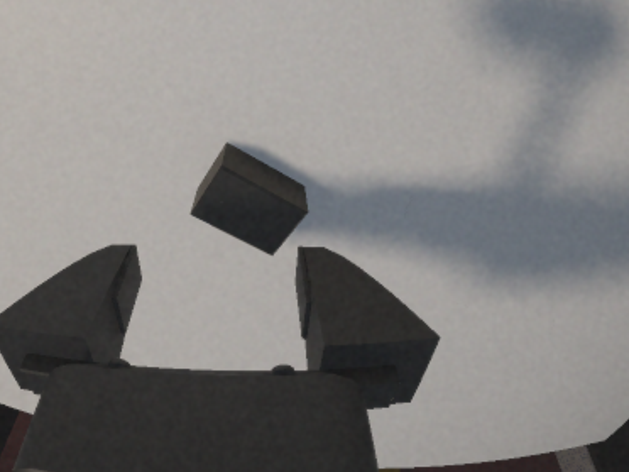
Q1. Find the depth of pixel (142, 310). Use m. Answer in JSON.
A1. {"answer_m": 0.216}

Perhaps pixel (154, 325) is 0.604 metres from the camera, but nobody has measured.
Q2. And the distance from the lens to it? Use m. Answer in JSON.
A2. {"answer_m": 0.223}

